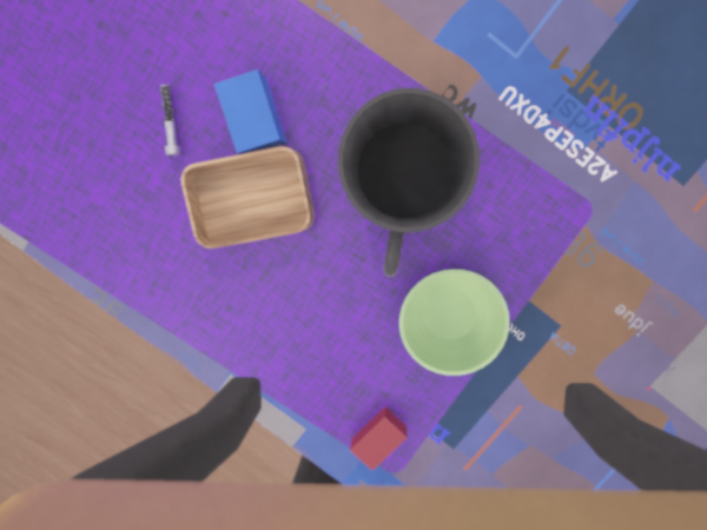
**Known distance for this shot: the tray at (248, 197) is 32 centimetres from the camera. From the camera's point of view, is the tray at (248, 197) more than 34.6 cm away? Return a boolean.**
false

